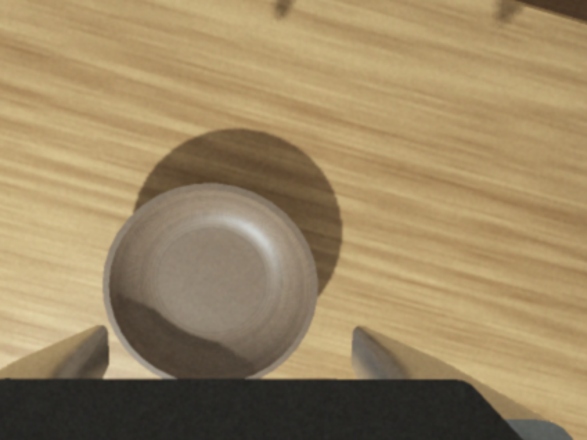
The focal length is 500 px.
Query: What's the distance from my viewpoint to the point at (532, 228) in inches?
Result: 10.1 inches.
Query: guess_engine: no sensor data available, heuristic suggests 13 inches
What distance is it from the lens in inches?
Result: 10.1 inches.
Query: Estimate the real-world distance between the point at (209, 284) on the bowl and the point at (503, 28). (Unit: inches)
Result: 6.9 inches.
